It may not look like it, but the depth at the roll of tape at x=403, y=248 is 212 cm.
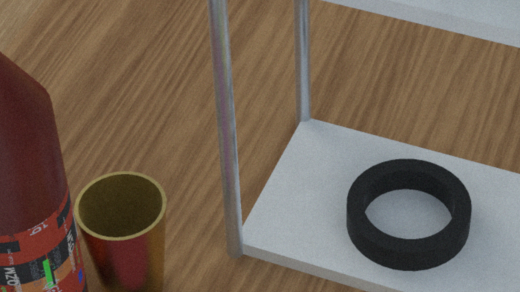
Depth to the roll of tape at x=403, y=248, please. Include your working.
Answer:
Depth = 212.0 cm (given)
So the depth is 212.0 cm.
